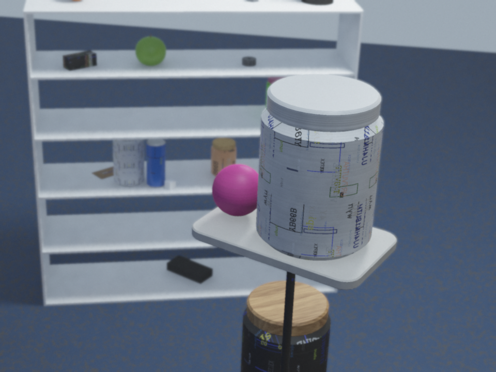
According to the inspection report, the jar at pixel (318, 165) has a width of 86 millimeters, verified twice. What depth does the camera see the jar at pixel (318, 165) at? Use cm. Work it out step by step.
True size ≈ 8.6 cm (as stated)
Opposite edges: (258, 164), (378, 170)
Size in the image = √((378 - 258)² + (170 - 164)²) = 120 px
Focal length ≈ 920 px
Distance = focal length · true size / size in the image = 920 · 8.6 / 120 = 65.9 cm
